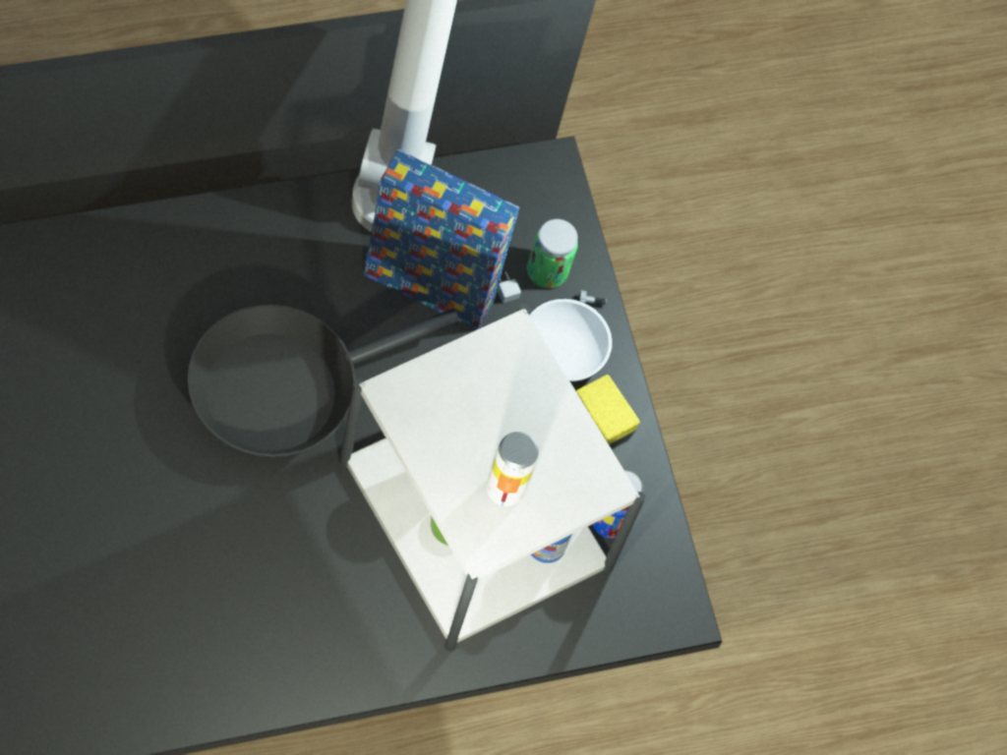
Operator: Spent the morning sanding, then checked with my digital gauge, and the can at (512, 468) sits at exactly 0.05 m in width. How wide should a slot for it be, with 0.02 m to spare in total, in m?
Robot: 0.07 m
